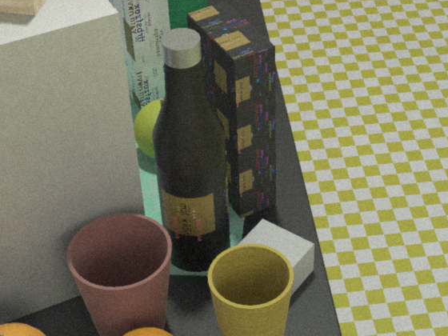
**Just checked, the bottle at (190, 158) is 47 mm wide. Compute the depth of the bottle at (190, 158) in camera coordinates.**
approximately 611 mm

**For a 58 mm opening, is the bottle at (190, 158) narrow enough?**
yes

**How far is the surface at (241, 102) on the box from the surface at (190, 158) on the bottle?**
approximately 64 mm

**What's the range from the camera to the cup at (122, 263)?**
approximately 647 mm

